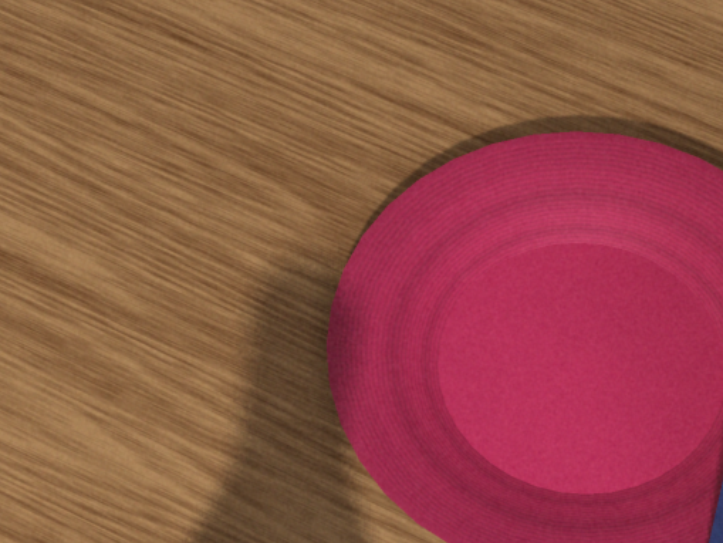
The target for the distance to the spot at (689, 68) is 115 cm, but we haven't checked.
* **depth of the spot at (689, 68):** 88.5 cm.
